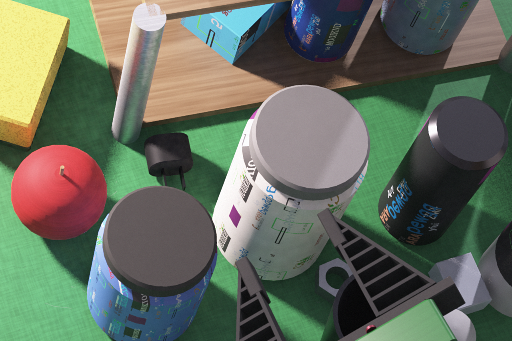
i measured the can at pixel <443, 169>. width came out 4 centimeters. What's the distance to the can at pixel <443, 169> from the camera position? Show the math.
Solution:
True span = 4.0 cm (given)
Edge pixels: (408, 150), (475, 192)
Span in pixels = √((475 − 408)² + (192 − 150)²) = 79 px
Focal length ≈ 1410 px
Distance from the camera = focal length × true span ÷ span in pixels = 1410 × 4.0 ÷ 79 = 71.4 cm
